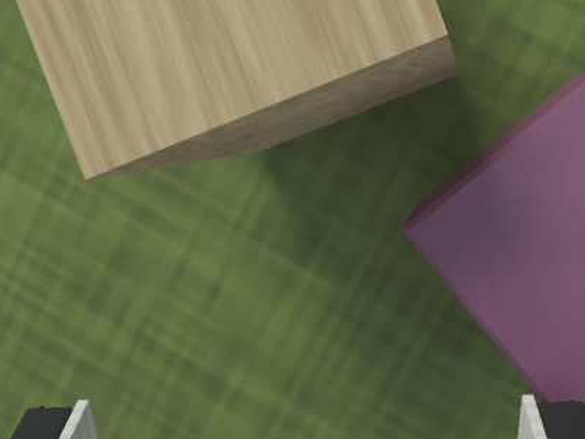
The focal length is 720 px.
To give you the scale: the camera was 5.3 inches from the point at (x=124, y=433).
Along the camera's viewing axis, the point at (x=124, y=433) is 5.3 inches out.
